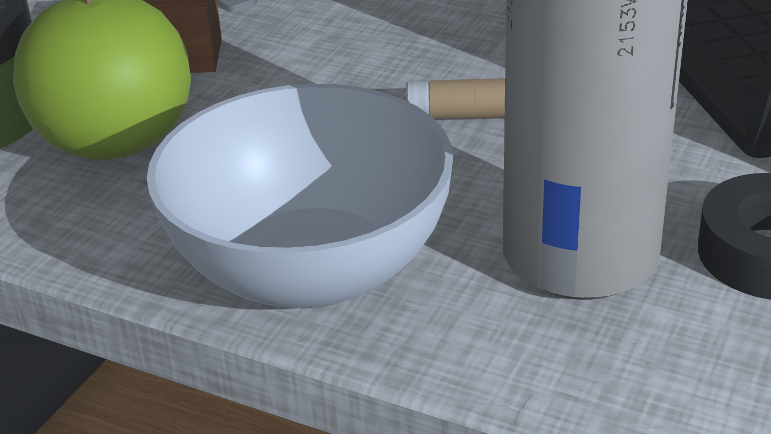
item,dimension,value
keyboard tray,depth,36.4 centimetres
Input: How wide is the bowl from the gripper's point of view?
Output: About 10.9 centimetres.
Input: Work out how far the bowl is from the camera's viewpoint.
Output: About 52.9 centimetres.
